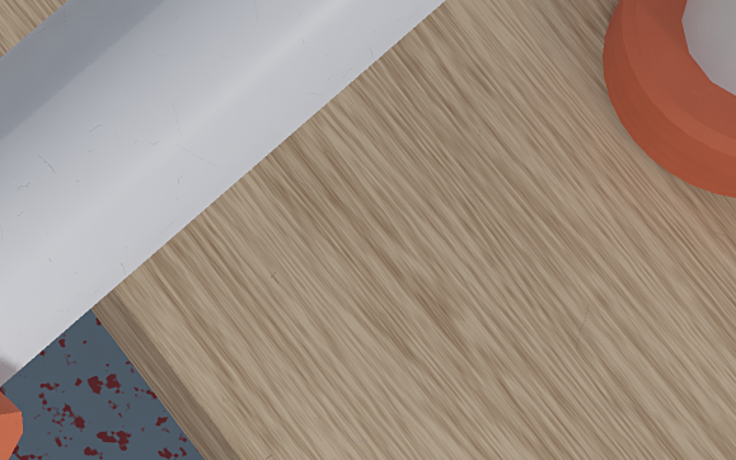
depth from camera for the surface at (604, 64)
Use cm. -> 150.7 cm.
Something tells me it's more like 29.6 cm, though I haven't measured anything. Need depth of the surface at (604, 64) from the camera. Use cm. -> 150.7 cm.
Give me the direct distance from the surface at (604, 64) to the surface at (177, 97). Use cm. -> 56 cm.
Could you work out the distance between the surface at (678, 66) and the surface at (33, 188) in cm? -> 55.6 cm.
